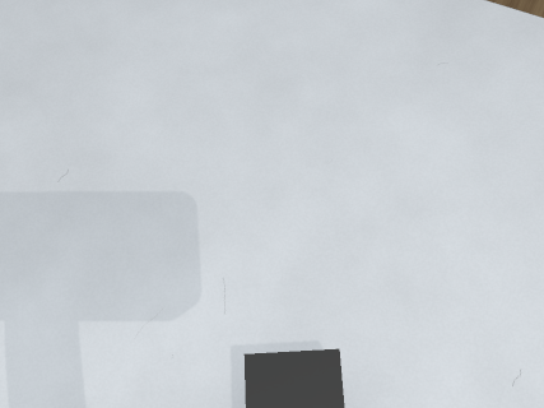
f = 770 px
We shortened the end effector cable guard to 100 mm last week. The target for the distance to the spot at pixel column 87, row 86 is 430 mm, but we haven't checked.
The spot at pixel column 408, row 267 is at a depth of 246 mm.
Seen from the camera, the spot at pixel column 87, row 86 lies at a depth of 285 mm.
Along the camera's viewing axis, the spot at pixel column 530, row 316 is 236 mm out.
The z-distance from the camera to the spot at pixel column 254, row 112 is 275 mm.
